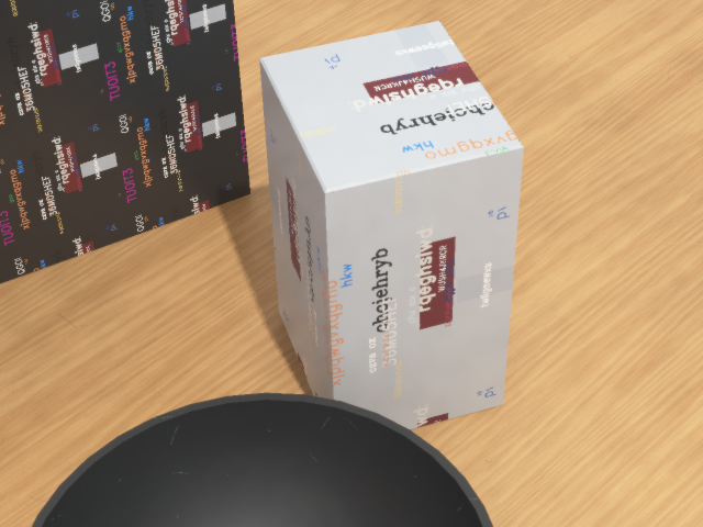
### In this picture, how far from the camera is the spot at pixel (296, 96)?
46.8 centimeters

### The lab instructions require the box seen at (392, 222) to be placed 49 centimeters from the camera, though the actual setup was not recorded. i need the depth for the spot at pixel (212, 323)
56.6 centimeters

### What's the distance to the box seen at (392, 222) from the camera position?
45.2 centimeters

